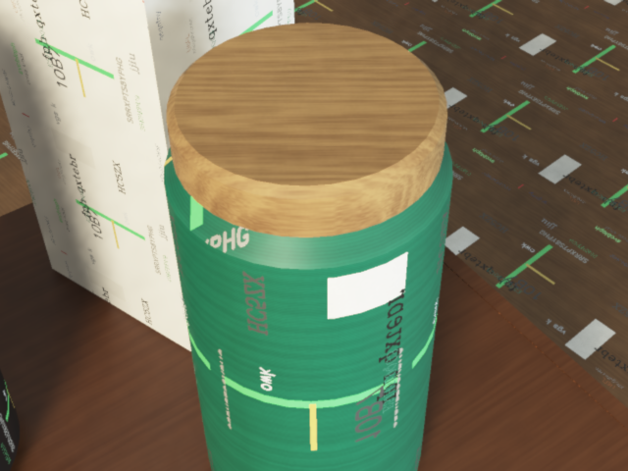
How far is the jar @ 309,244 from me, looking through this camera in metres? 0.213 metres
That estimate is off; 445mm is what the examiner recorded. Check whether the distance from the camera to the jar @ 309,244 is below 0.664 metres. yes
